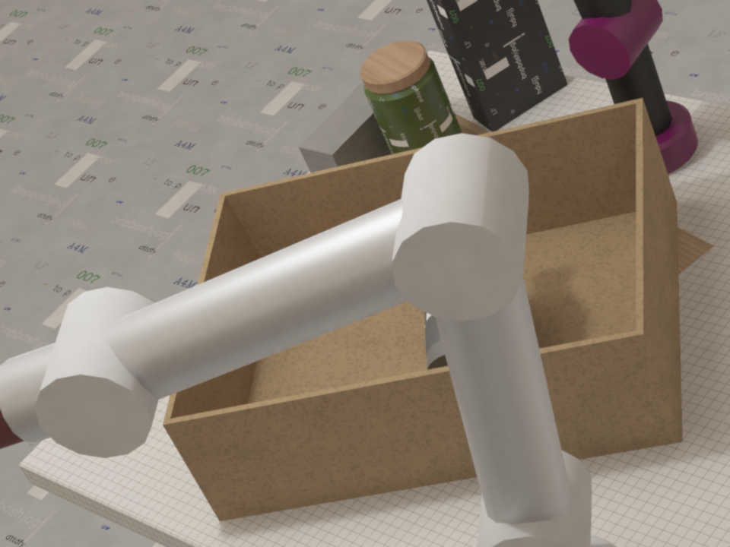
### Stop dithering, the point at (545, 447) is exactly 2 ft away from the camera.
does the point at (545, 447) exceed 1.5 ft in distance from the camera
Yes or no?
yes

